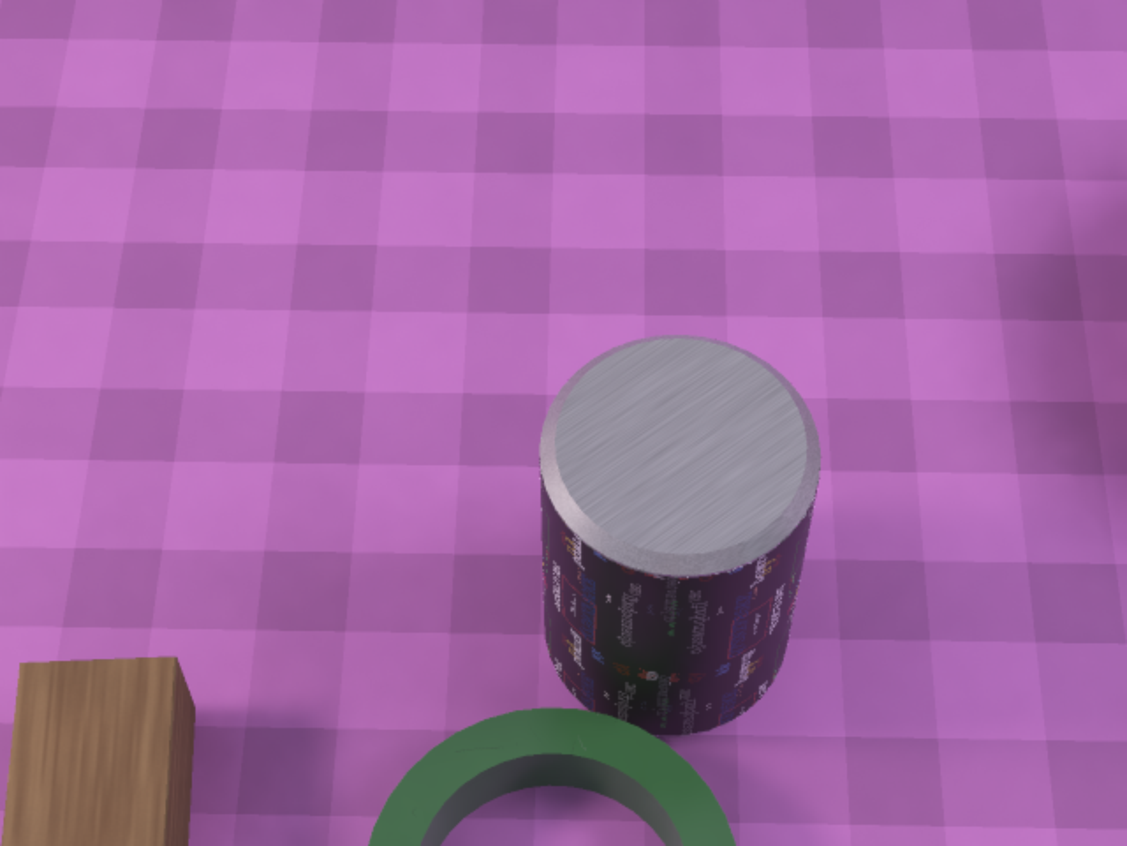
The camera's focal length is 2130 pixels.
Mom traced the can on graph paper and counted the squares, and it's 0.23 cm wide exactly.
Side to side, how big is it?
About 7 cm, going by the photo. Is 0.23 cm a typo?
